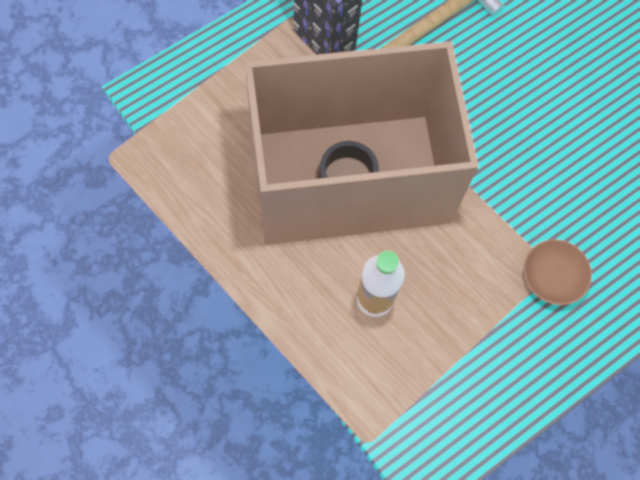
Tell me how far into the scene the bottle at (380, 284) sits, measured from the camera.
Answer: 1.25 meters
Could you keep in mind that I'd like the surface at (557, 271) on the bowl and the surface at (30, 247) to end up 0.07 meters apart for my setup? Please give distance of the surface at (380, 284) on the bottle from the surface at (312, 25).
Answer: 0.47 meters
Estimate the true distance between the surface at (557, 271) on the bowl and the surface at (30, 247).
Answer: 1.34 meters
